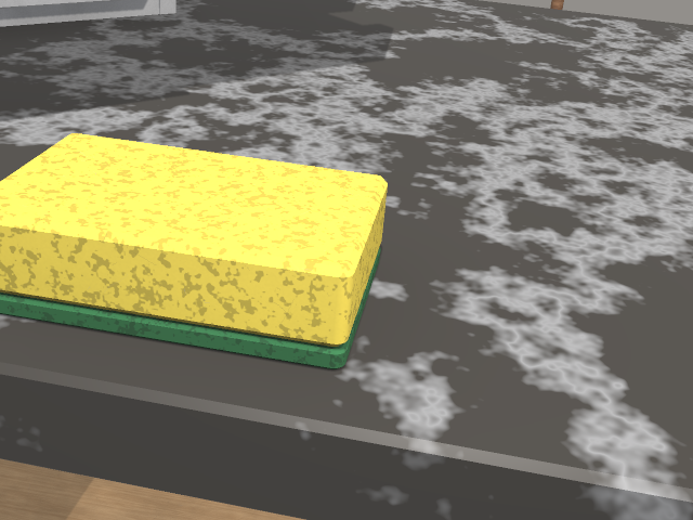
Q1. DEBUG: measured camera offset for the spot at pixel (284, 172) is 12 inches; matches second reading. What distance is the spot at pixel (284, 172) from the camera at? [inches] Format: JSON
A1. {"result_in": 12}

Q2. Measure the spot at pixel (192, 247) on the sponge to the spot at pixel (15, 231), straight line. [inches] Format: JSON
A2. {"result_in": 2.1}

